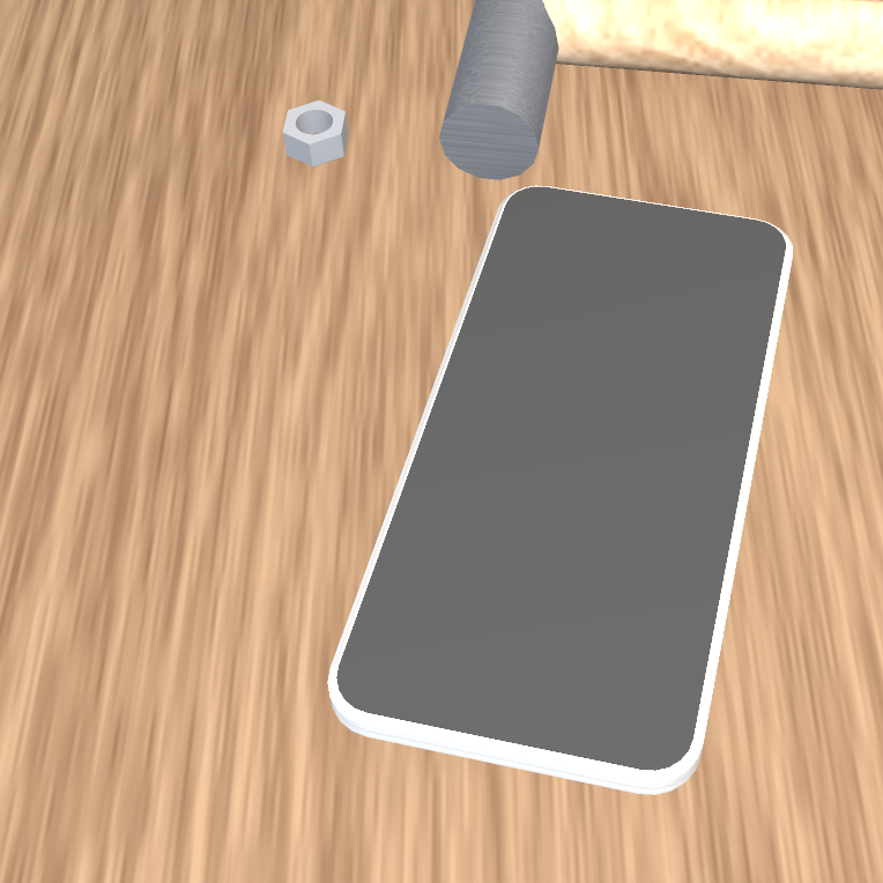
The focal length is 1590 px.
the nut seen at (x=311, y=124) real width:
18 millimeters
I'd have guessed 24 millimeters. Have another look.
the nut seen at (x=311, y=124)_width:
18 millimeters
